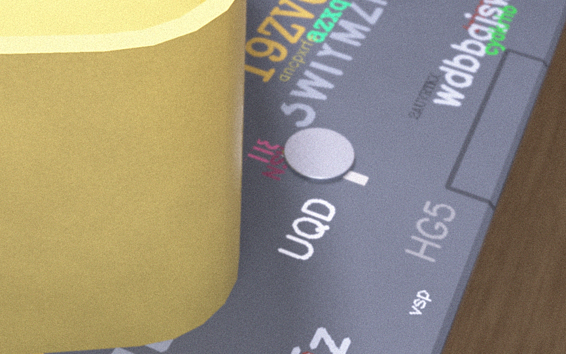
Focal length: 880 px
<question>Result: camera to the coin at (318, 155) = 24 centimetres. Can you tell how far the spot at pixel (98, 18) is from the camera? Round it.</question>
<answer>Depth: 27 centimetres.</answer>
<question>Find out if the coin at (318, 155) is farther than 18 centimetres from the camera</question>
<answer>Yes</answer>
